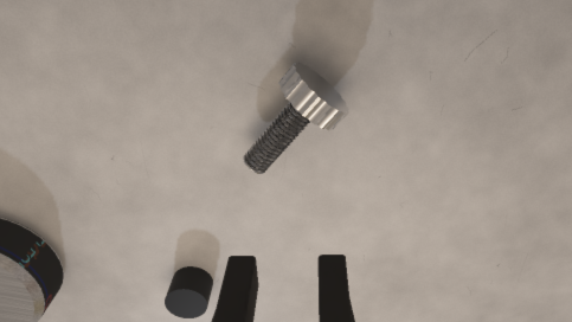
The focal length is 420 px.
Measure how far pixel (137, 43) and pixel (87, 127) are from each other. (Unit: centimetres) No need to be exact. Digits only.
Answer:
6
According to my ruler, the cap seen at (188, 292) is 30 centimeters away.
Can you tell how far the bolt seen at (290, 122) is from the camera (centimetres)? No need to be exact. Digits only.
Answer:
23
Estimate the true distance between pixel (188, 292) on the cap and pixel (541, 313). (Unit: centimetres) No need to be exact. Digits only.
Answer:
28
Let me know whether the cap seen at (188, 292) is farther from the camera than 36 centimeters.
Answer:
no
